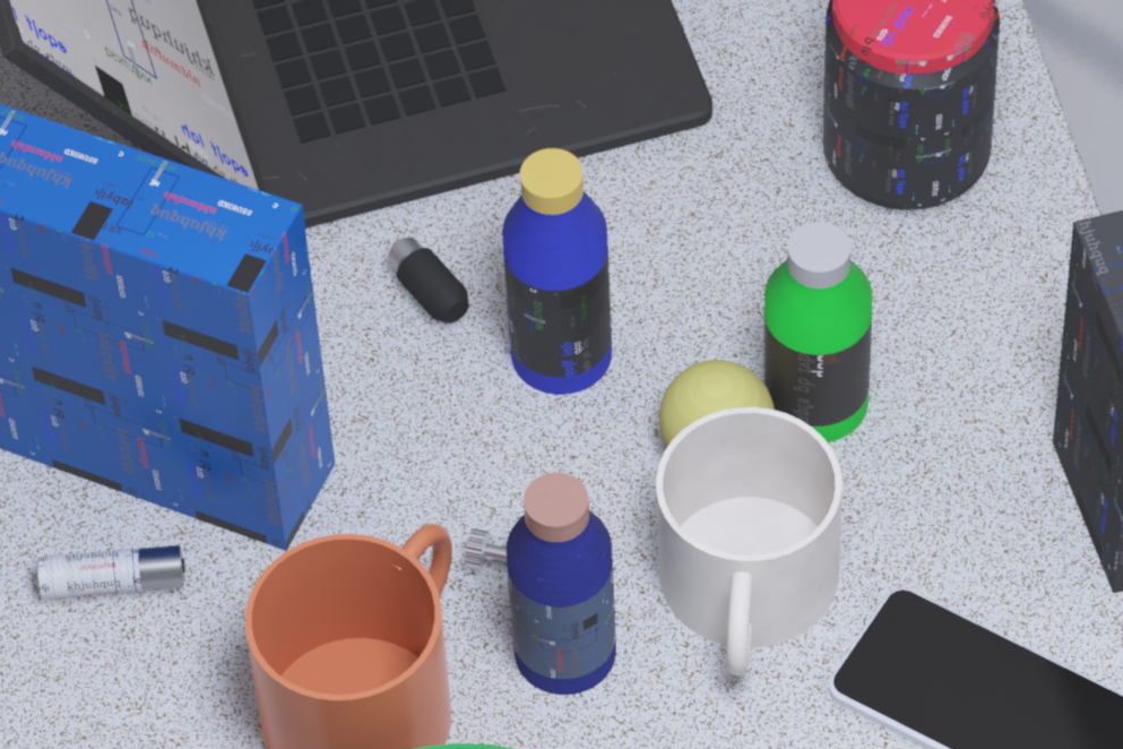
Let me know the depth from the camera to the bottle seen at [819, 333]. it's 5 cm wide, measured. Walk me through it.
Real size = 5.0 cm (from the question)
Opposite edges: (765, 330), (871, 333)
Size in pixels = sqrt((871 - 765)**2 + (333 - 330)**2) = 106 px
Focal length ~ 4670 px
Distance = focal length * real size / size in pixels = 4670 * 5.0 / 106 = 220.3 cm
